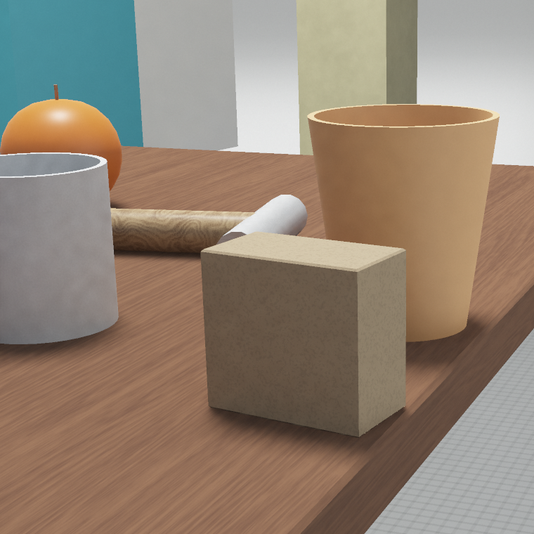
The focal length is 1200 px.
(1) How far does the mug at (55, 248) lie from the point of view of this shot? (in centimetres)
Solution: 53.6 centimetres
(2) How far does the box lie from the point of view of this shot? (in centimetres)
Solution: 43.1 centimetres
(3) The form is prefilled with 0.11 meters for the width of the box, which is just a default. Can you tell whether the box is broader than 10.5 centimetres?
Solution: nope
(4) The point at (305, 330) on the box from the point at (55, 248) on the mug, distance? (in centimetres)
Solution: 16.2 centimetres
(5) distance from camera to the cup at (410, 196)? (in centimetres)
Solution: 51.3 centimetres
